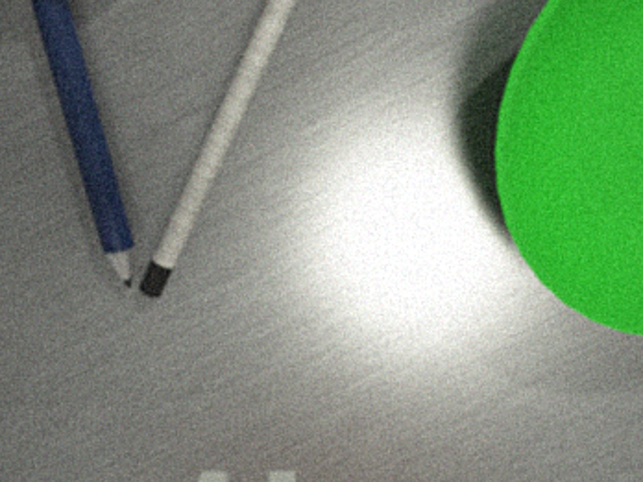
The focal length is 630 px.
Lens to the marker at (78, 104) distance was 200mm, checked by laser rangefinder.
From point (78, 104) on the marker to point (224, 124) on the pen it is 47mm.
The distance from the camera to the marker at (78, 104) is 200mm.
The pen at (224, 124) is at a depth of 207mm.
